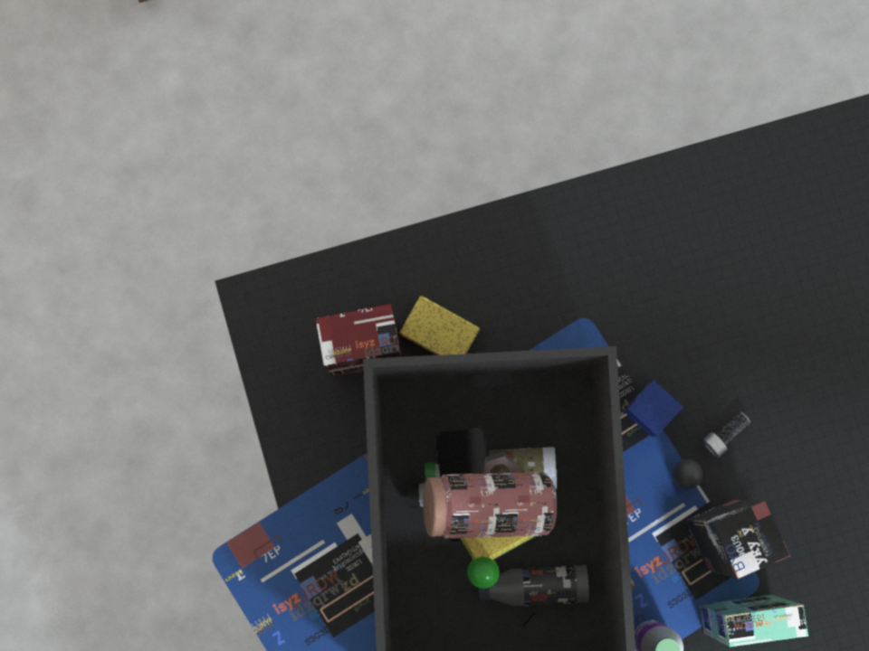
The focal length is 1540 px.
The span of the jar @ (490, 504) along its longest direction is 16 cm.
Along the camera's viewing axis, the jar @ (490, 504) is 180 cm out.
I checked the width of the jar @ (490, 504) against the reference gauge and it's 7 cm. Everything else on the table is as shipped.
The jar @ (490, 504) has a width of 7 cm.
